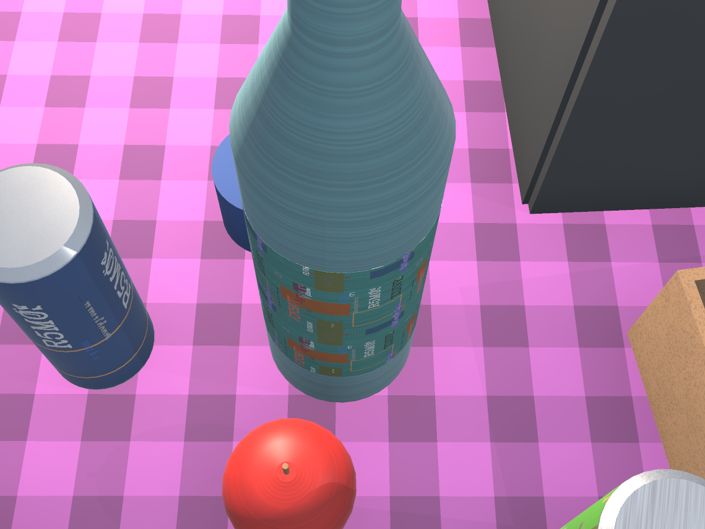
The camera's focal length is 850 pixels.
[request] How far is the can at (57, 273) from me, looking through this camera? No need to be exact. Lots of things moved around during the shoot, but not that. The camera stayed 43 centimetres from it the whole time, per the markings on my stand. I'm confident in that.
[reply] 43 centimetres
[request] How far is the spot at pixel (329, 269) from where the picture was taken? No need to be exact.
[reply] 40 centimetres
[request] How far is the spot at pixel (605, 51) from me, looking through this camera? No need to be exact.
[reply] 48 centimetres
